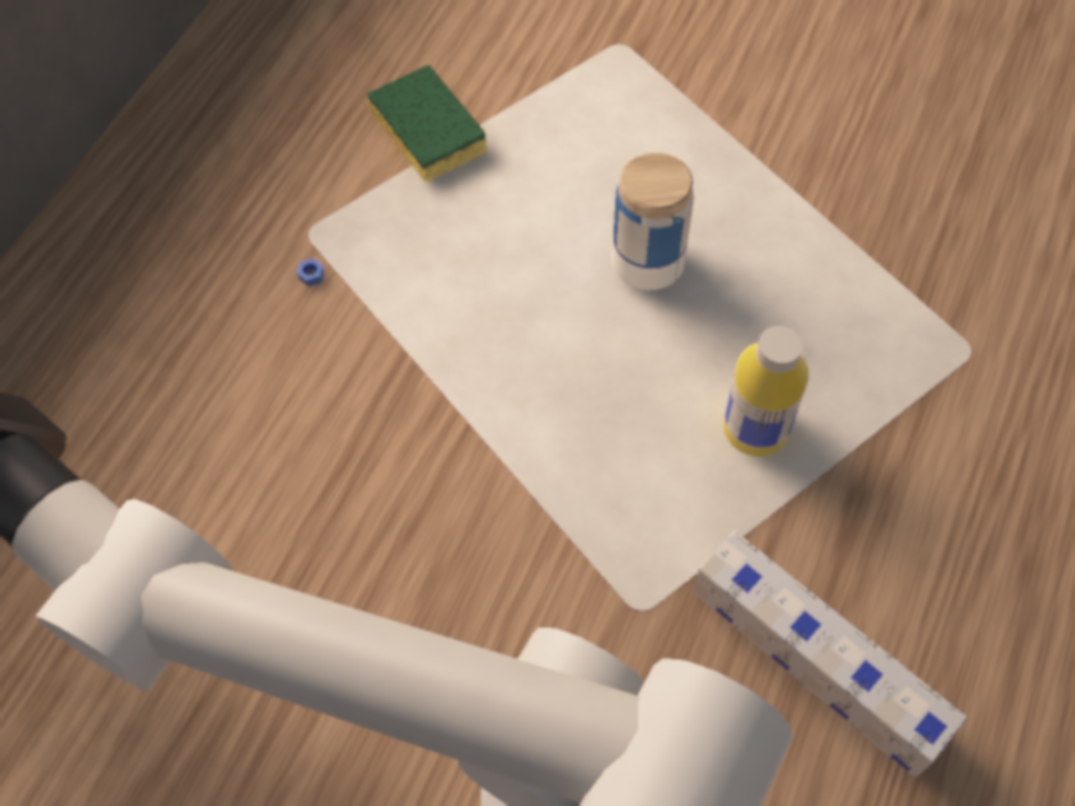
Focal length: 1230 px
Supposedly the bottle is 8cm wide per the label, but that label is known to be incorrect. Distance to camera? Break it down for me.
True span ≈ 4.9 cm
Endpoints: (733, 379), (800, 402)
Apparent span = √((800 - 733)² + (402 - 379)²) = 71 px
Depth = focal length · true span / apparent span = 1230 · 4.9 / 71 = 84.9 cm
